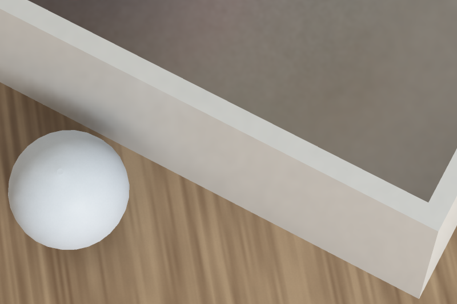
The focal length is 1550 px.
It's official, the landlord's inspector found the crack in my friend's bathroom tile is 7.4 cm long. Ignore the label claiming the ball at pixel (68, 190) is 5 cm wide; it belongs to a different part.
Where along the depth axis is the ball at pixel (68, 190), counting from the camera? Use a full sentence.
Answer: Along the camera's viewing axis, the ball at pixel (68, 190) is 71 cm out.
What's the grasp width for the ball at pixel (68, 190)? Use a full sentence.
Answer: The true width of the ball at pixel (68, 190) is 5.6 cm.
